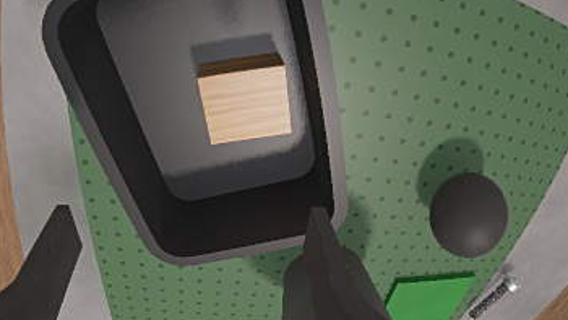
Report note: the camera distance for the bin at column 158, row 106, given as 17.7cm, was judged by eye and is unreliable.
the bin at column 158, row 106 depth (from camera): 18.9cm.
